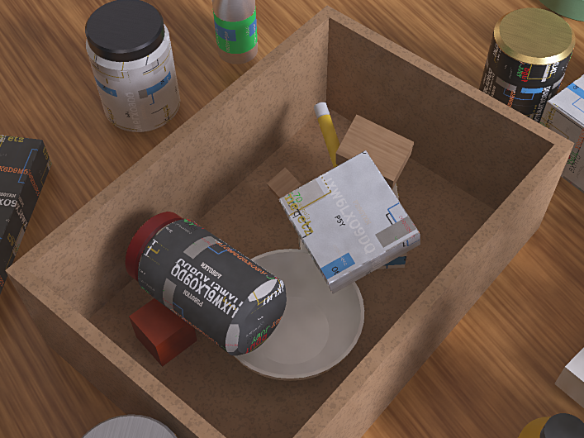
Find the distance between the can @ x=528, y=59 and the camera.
759 millimeters
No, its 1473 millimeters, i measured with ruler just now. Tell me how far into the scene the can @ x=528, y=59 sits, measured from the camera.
1473 millimeters
